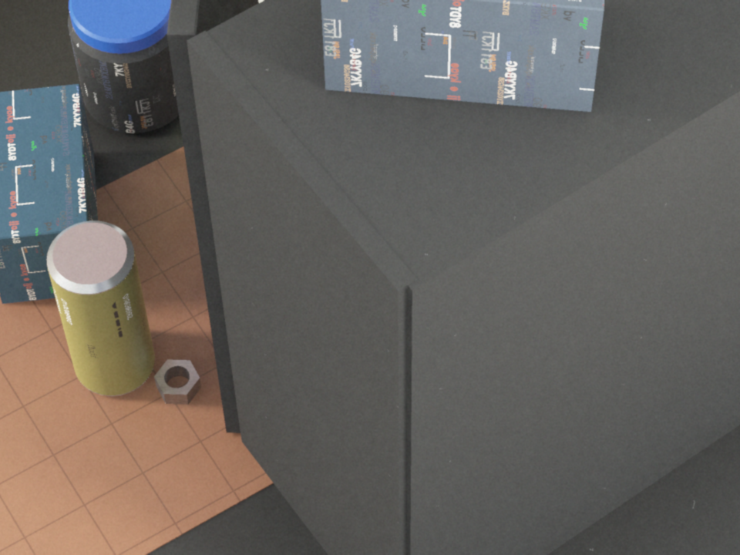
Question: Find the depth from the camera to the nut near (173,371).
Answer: It's about 1.384 metres away.

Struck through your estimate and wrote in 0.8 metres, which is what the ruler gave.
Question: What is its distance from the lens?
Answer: Depth: 0.8 metres.

